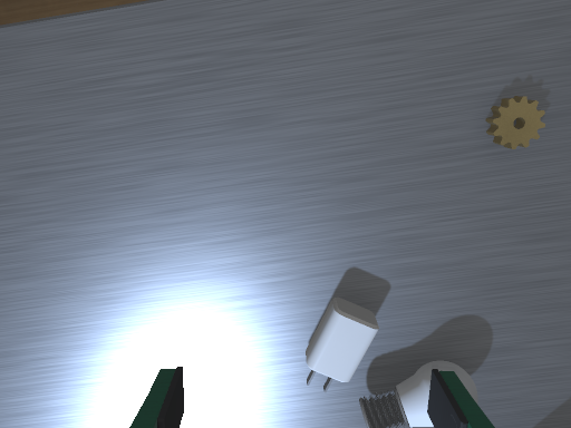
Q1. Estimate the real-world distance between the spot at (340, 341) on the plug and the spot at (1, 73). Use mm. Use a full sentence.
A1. A straight line from the spot at (340, 341) on the plug to the spot at (1, 73) would be 261 mm long.

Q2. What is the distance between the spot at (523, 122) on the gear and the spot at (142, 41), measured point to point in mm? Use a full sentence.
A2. The direct distance between the spot at (523, 122) on the gear and the spot at (142, 41) works out to 226 mm.

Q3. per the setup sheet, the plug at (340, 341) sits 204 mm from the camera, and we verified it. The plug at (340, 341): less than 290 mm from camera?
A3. Yes.

